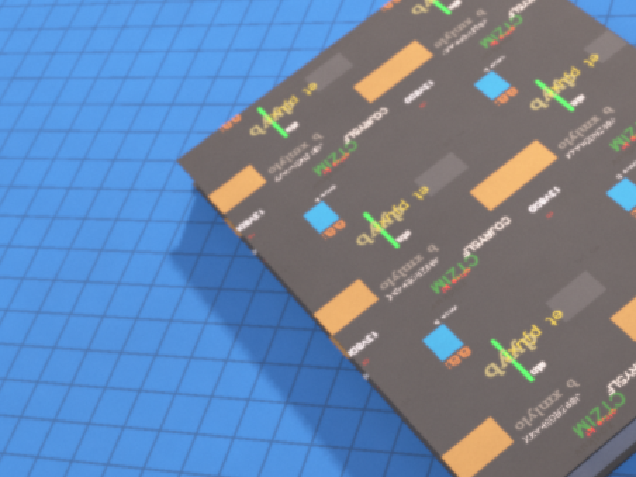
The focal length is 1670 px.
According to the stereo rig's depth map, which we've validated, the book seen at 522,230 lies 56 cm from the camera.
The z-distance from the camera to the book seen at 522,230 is 56 cm.
